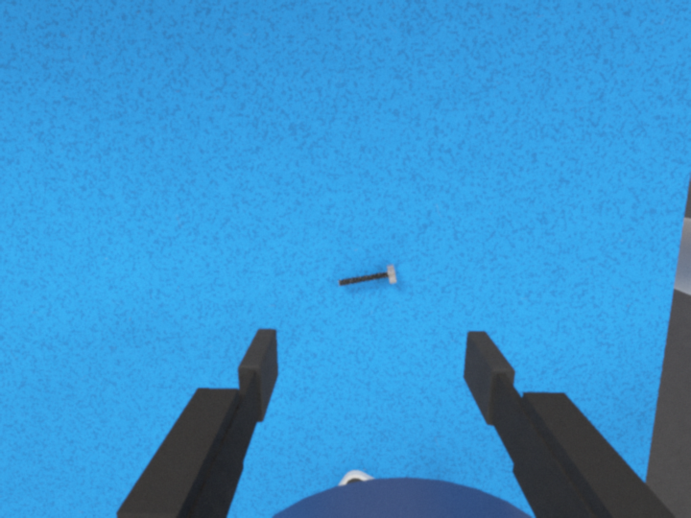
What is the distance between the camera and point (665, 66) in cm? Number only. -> 27.1
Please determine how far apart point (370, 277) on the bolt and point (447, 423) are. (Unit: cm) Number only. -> 14.5
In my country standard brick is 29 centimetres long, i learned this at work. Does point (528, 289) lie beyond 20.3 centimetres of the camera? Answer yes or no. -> Yes.
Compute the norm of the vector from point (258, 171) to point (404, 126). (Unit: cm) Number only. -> 11
